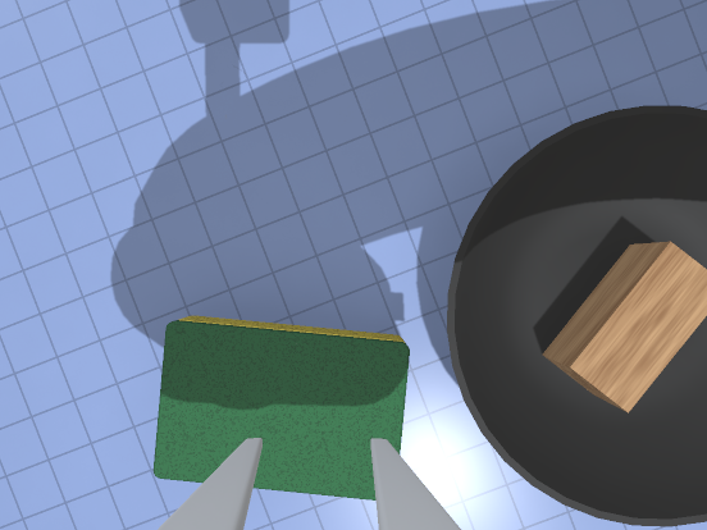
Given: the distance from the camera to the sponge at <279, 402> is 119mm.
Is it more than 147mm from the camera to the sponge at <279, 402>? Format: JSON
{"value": false}
